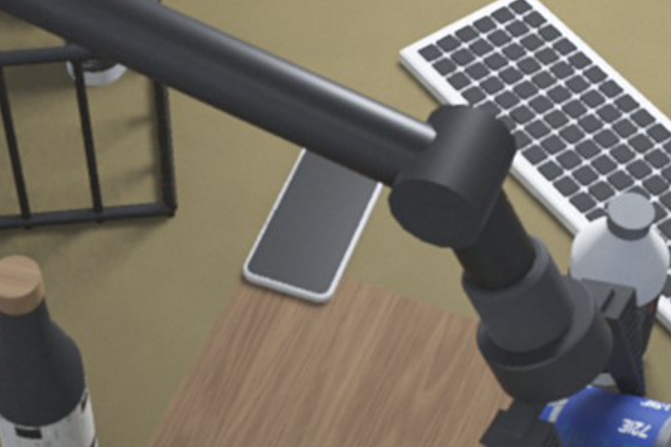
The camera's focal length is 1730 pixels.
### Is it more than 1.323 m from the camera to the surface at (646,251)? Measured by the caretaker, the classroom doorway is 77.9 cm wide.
no

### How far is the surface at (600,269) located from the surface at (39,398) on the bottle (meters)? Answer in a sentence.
It comes to 0.373 m.

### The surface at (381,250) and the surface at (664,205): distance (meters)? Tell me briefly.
Just about 0.217 m.

